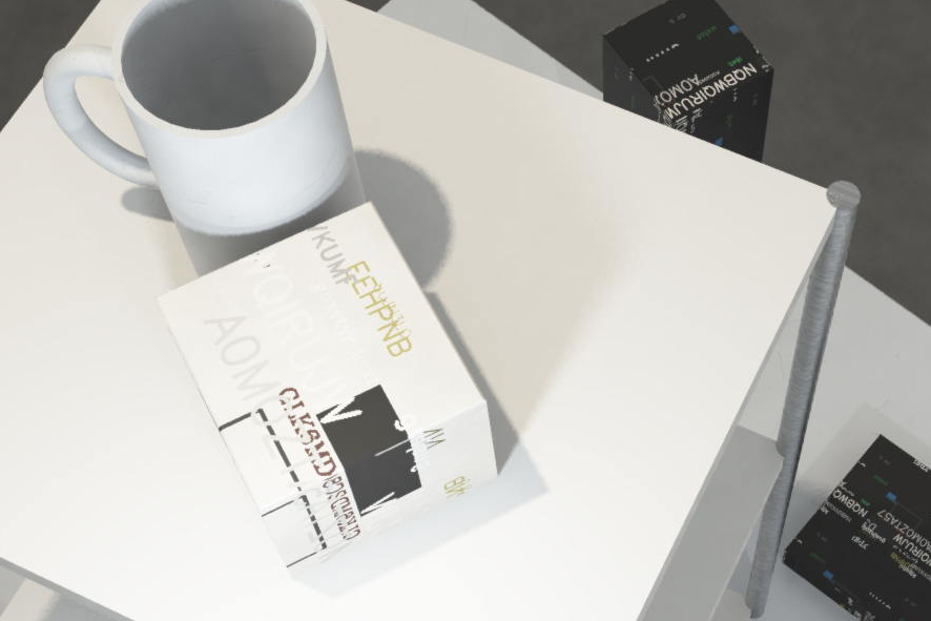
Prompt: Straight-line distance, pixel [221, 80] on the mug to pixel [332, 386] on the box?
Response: roughly 126 mm

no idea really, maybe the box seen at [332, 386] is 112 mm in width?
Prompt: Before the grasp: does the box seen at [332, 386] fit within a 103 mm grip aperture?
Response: yes

